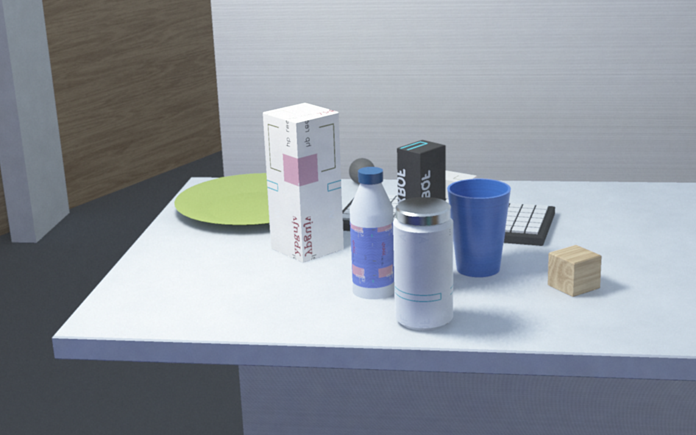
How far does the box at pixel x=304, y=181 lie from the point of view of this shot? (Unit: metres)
1.41
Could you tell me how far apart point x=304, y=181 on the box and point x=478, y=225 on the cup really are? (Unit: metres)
0.23
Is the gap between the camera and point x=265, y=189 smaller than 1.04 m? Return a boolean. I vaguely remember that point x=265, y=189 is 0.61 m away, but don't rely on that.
False
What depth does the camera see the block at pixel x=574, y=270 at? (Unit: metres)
1.3
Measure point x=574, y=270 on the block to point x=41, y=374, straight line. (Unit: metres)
2.17
